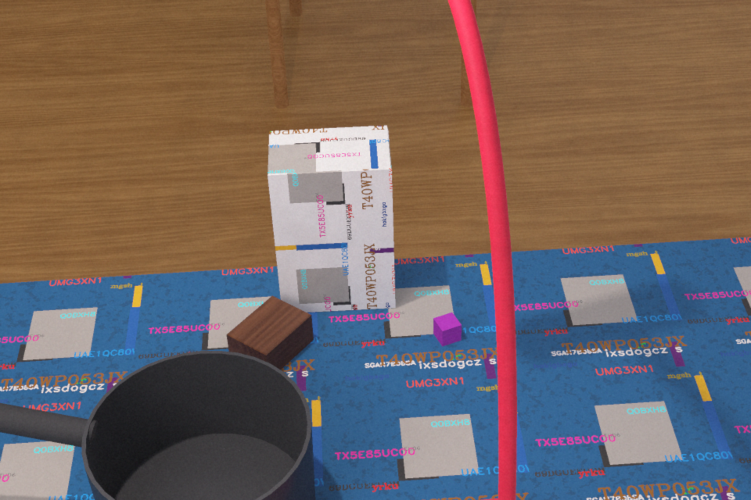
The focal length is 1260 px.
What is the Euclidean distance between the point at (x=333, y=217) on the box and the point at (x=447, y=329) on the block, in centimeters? Roughly 14.2 centimetres.
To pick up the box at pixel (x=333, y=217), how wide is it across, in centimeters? Roughly 10.4 centimetres.
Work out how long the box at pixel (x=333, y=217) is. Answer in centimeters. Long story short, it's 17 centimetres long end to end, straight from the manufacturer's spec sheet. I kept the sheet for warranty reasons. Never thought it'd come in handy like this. 17 centimetres.
